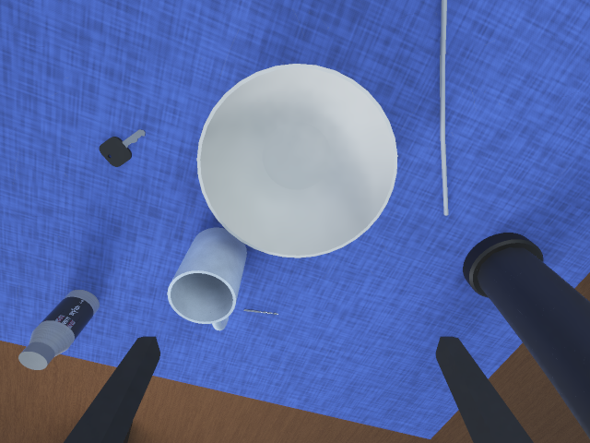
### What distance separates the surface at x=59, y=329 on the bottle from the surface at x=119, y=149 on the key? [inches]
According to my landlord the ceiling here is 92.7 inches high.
8.8 inches

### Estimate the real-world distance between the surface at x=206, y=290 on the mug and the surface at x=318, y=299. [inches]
6 inches

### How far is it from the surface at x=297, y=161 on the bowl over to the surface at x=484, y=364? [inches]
17.4 inches

